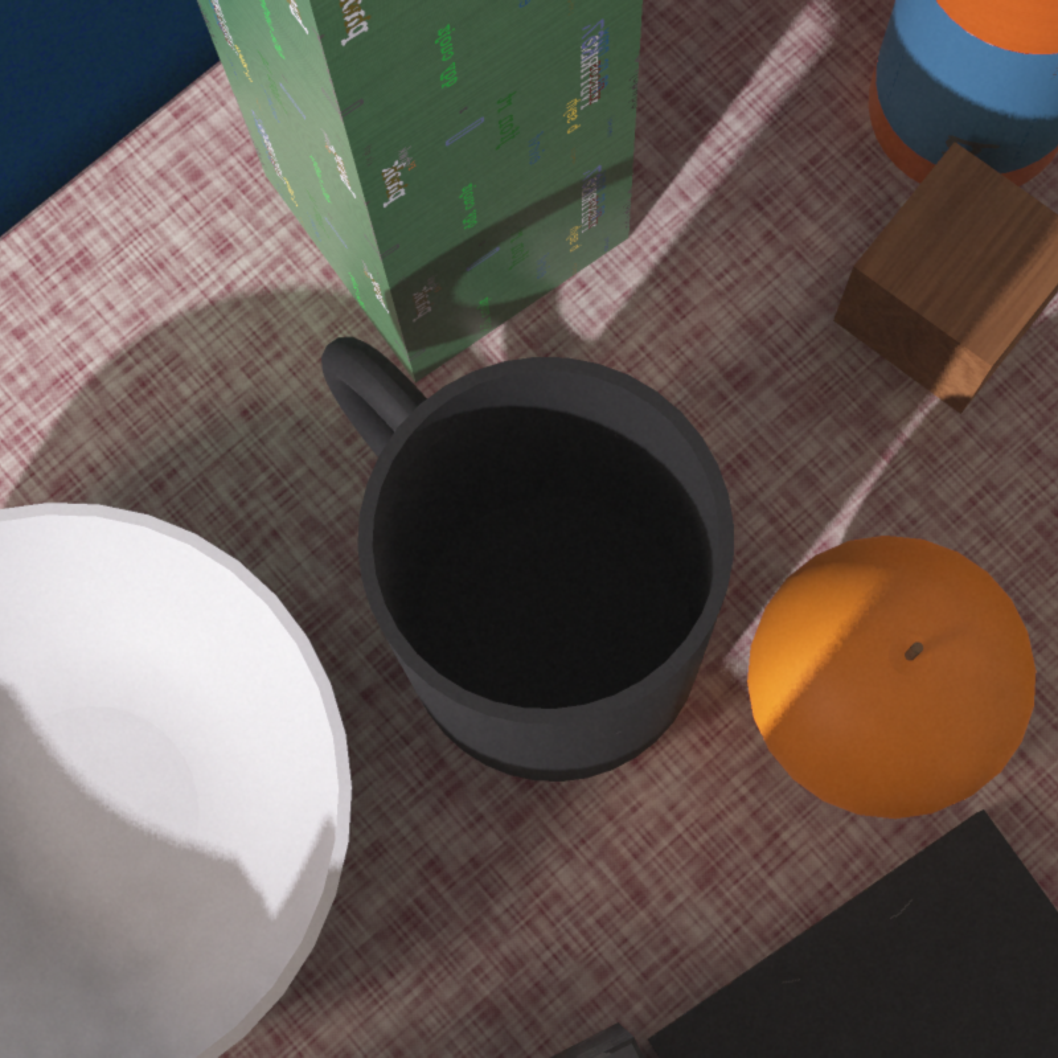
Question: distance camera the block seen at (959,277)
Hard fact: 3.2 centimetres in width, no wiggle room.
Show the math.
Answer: Actual span ≈ 3.2 cm (given)
Edges: (887, 224), (1028, 327)
Span in the image = √((1028 − 887)² + (327 − 224)²) = 175 px
Focal length ≈ 2020 px
Distance from the camera = focal length × actual span / span in the image = 2020 × 3.2 / 175 = 36.9 cm
